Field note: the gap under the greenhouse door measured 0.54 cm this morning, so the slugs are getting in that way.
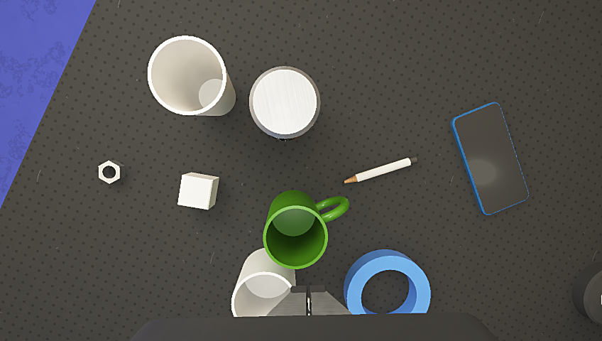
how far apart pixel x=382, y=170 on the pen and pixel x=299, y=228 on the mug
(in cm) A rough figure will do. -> 14 cm
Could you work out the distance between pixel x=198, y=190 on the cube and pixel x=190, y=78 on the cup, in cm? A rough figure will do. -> 13 cm
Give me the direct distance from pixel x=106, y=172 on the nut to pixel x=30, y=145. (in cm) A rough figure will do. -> 10 cm
